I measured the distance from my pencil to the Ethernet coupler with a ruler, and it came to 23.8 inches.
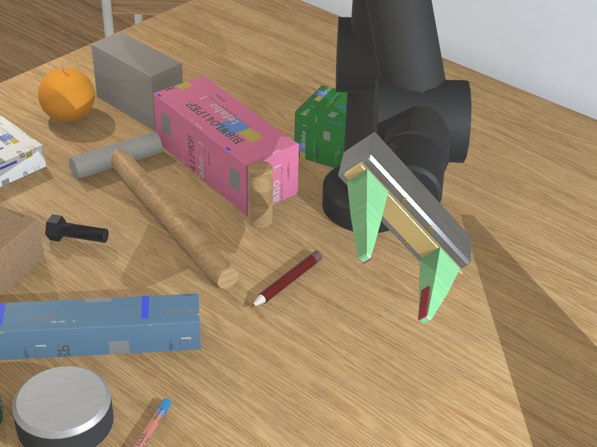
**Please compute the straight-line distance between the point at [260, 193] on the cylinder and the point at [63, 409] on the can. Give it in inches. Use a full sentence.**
The Euclidean distance from the point at [260, 193] on the cylinder to the point at [63, 409] on the can measures 13.6 inches.

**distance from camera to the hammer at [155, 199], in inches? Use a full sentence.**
The camera is separated from the hammer at [155, 199] by 45.7 inches.

